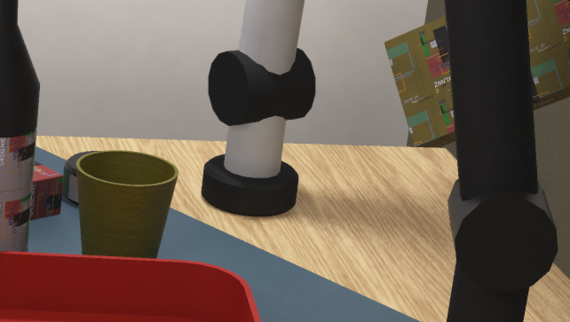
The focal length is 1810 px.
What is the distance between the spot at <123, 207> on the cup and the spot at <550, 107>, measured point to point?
297 cm.

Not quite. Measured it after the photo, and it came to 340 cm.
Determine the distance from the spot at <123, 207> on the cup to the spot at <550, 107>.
340 cm.

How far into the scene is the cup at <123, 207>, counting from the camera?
179 cm.

